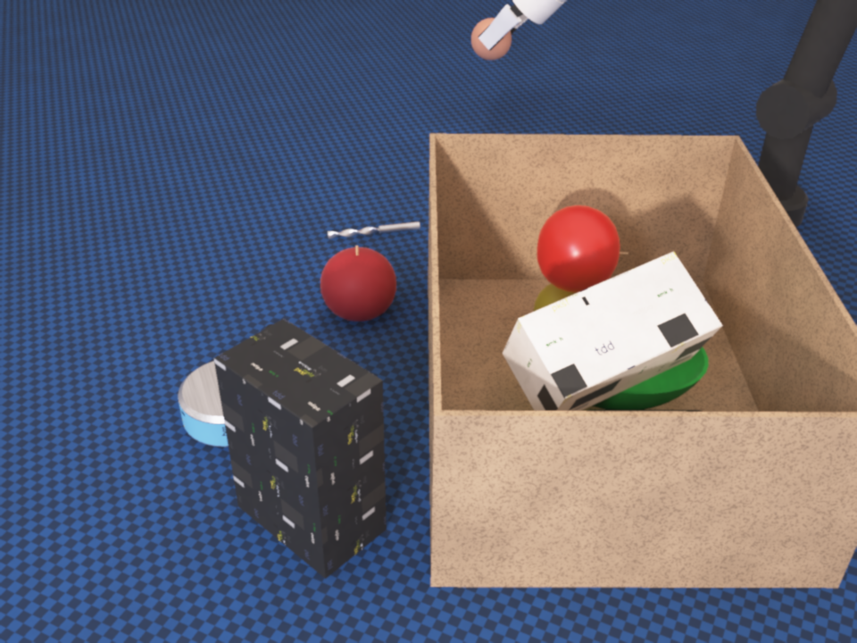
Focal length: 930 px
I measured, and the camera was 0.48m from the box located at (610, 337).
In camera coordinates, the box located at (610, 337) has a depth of 0.48m.
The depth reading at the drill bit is 0.79m.
